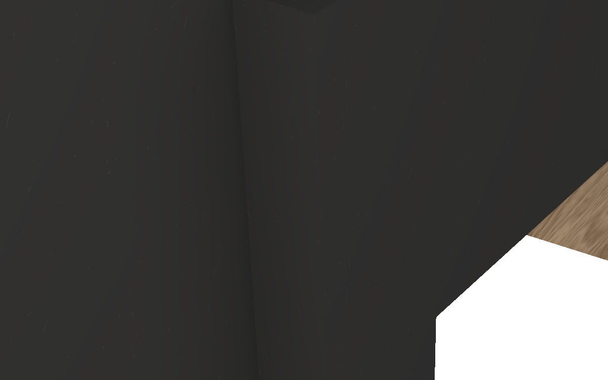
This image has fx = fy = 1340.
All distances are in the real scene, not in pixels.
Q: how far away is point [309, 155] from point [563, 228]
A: 183.8 cm
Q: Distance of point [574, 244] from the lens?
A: 208.5 cm
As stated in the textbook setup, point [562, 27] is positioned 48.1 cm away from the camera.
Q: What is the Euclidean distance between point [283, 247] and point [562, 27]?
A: 17.6 cm
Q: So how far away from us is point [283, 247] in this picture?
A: 35.5 cm
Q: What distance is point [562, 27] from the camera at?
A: 48.1 cm
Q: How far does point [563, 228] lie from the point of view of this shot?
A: 212.2 cm
